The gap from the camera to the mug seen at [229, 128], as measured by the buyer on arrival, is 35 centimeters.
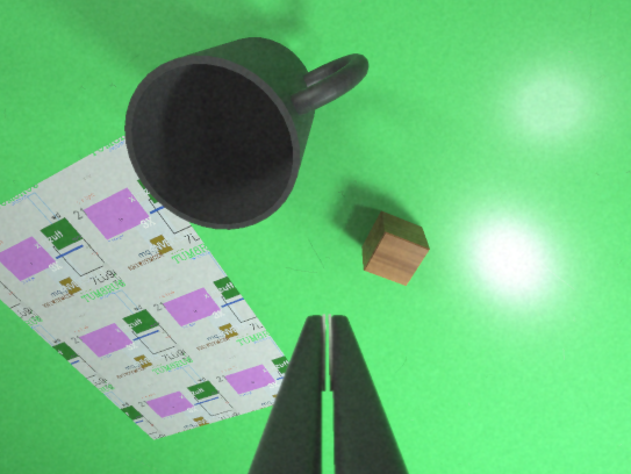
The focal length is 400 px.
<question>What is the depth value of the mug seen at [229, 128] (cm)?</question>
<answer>35 centimeters</answer>
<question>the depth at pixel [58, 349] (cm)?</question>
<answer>50 centimeters</answer>
